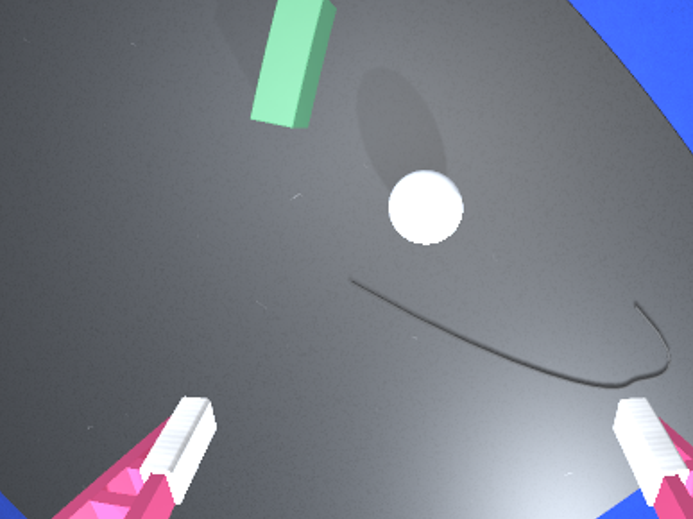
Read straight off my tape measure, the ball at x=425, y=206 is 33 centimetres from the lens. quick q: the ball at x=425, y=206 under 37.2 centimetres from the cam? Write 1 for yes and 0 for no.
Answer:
1
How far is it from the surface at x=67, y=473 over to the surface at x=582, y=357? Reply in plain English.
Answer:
52.7 centimetres
